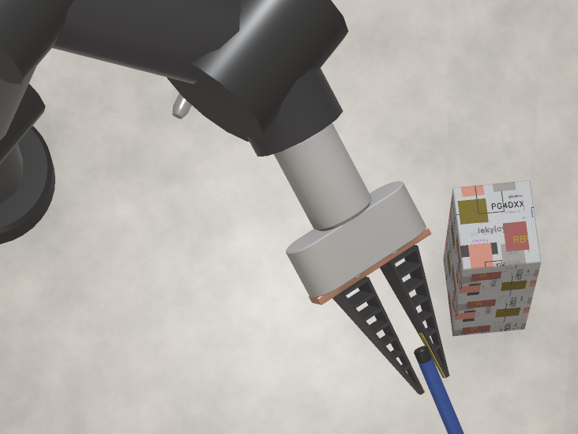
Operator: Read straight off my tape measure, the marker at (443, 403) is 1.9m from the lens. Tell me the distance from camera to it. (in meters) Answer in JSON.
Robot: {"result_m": 1.9}
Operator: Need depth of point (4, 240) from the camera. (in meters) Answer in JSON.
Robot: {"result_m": 2.3}
